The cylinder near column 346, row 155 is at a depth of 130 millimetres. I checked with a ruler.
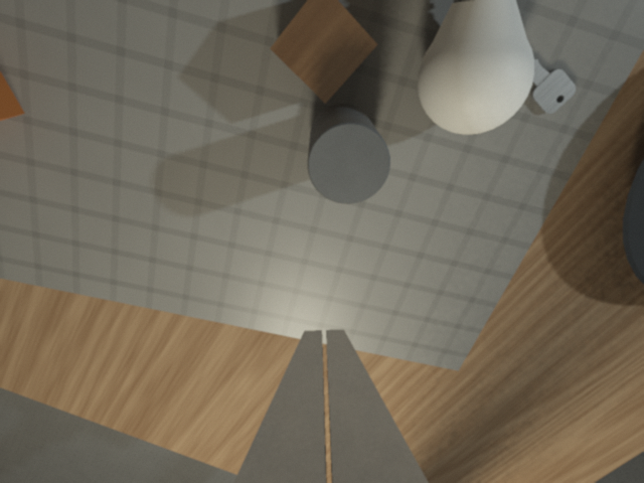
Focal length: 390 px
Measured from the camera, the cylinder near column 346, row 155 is 130 millimetres away.
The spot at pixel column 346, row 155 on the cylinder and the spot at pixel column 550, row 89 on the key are 99 millimetres apart.
